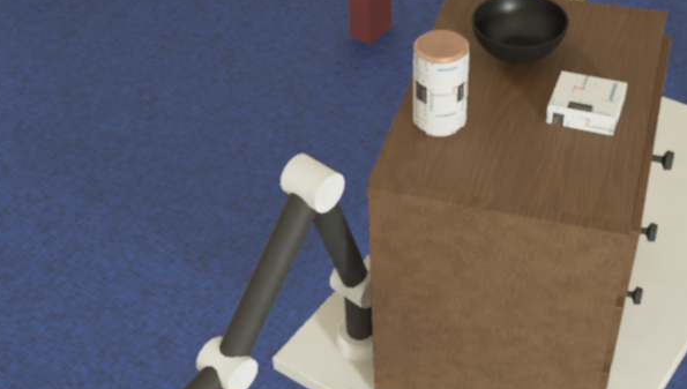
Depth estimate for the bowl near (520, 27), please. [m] Around 1.5 m.
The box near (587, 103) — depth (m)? Around 1.34 m.
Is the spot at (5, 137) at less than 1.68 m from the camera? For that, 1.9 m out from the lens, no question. No.
